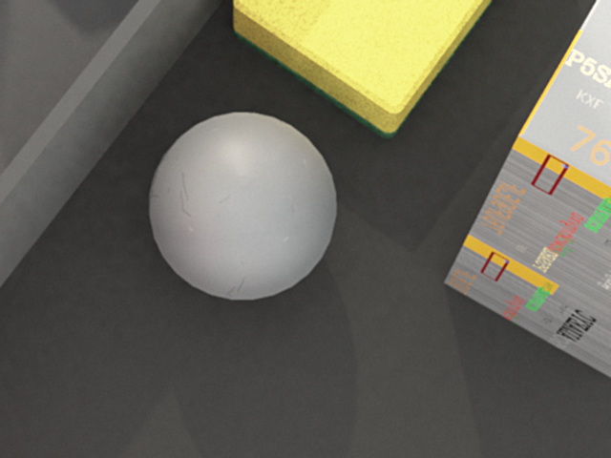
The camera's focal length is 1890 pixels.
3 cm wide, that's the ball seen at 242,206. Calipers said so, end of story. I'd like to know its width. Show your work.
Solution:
True size = 3.0 cm (as stated)
No estimate is needed, so the answer is 3.0 cm.
